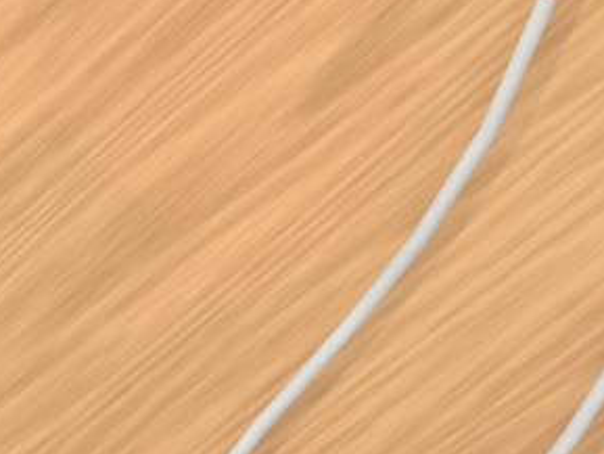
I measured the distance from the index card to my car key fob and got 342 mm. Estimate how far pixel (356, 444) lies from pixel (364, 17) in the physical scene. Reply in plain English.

Straight line: 139 mm.

